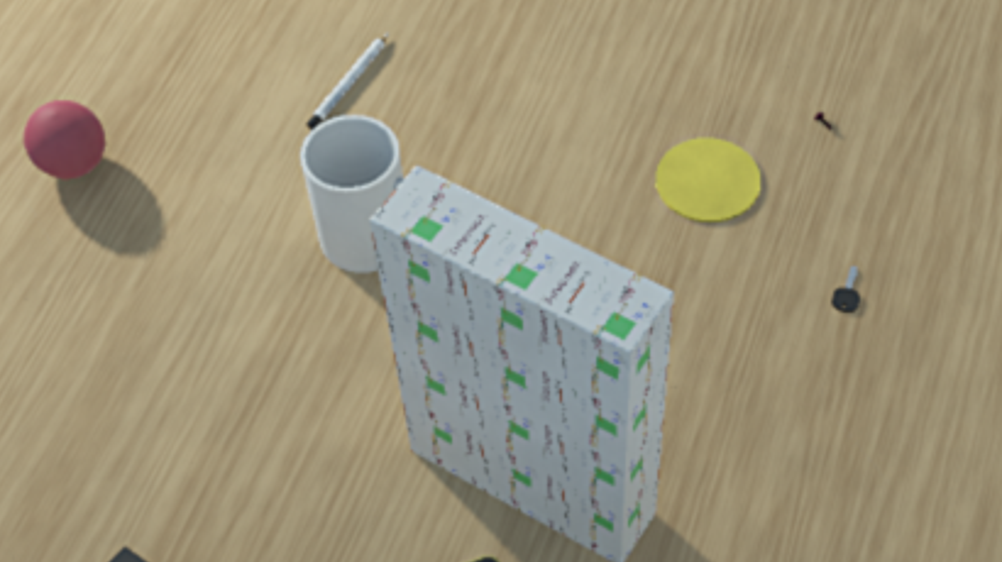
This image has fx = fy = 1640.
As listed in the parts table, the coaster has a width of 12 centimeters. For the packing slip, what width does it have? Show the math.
Actual span ≈ 12.0 cm (from the question)
No estimate is needed, so the answer is 12.0 cm.
